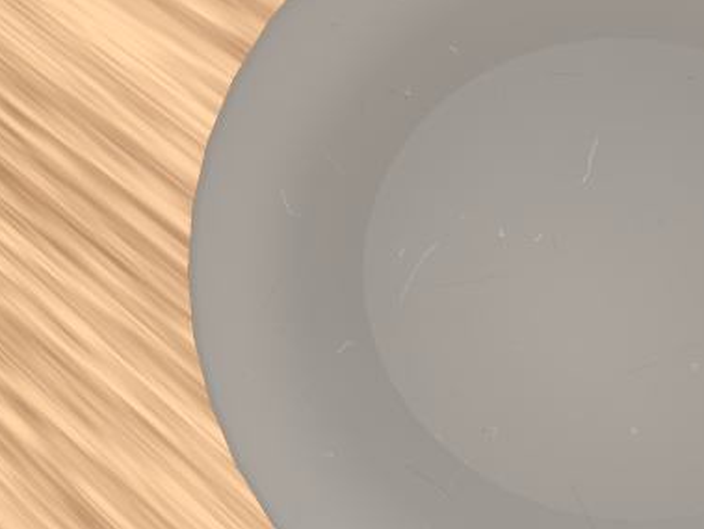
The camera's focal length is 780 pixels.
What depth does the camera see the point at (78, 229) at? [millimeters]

238

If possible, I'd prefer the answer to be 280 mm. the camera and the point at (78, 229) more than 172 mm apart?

yes

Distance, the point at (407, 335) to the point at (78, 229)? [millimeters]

107

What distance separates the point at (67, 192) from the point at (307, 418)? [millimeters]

103

